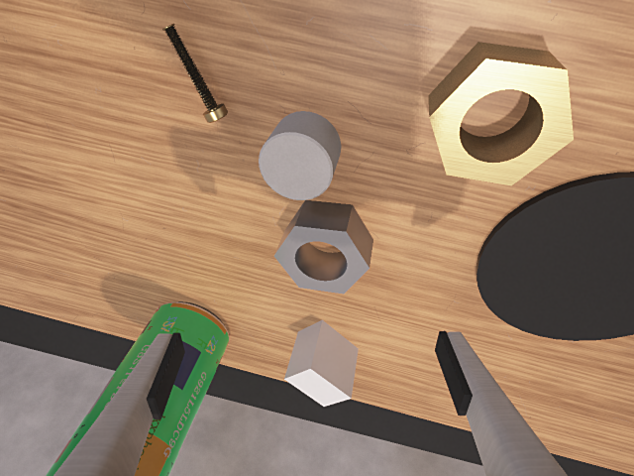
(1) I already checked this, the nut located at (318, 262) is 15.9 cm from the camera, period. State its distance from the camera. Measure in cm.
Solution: 15.9 centimeters
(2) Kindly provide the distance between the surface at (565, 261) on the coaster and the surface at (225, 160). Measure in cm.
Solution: 13.1 centimeters
